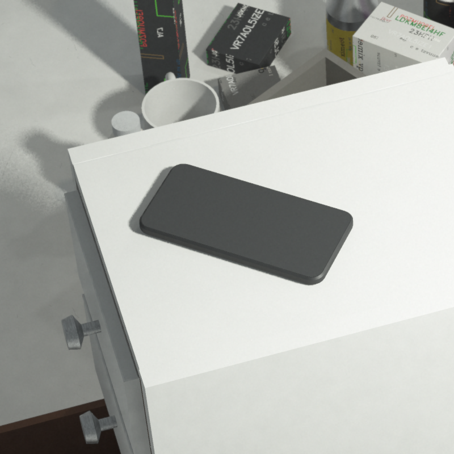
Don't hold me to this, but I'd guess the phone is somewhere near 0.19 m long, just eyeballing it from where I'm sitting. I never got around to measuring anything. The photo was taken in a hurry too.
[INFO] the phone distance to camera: 1.63 m.
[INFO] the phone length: 0.15 m.
